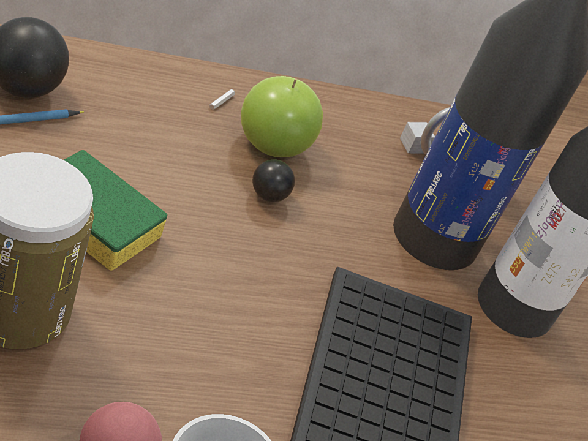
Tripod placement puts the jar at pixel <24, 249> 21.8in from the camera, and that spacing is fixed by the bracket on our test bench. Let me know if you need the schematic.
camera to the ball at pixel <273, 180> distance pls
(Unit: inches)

Around 29.4in.

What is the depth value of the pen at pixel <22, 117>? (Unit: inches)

Around 29.4in.

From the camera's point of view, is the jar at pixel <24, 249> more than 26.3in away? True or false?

False.

